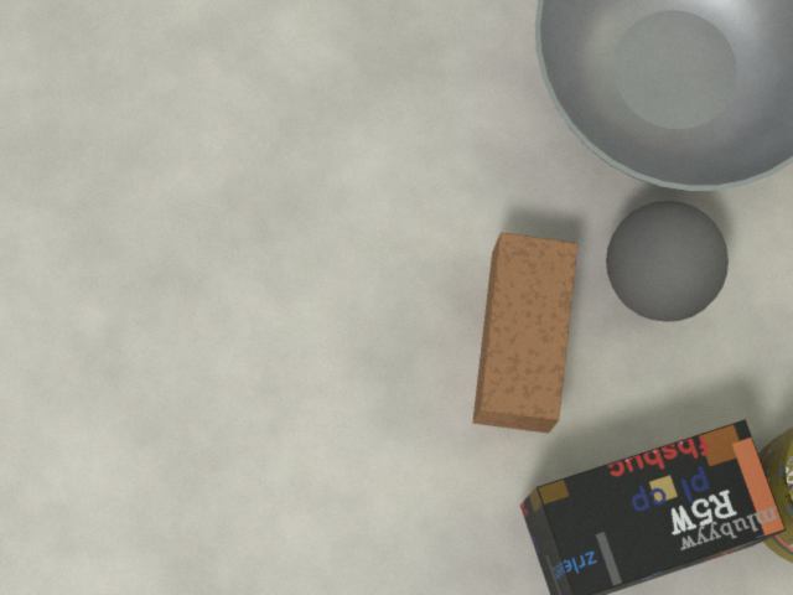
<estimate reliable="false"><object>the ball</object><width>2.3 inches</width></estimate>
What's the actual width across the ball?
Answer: 2.6 inches
